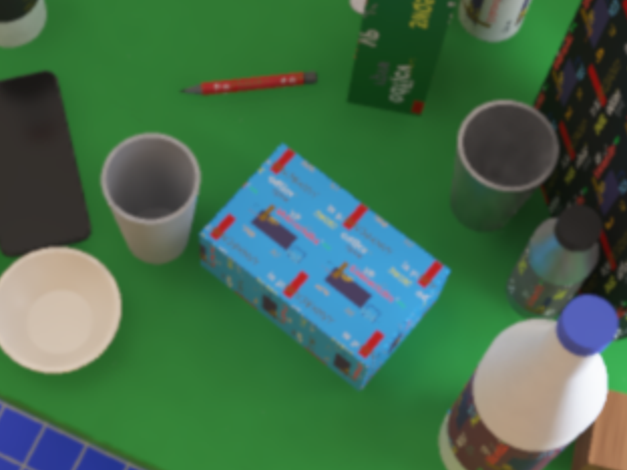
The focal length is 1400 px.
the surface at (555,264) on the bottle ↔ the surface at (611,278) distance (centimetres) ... 5.5
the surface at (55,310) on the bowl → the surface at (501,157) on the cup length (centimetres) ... 36.4
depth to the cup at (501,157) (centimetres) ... 109.7
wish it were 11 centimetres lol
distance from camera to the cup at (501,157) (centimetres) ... 109.7
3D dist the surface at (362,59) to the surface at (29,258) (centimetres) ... 29.6
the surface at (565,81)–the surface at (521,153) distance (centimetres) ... 7.9
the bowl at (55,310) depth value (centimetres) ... 106.3
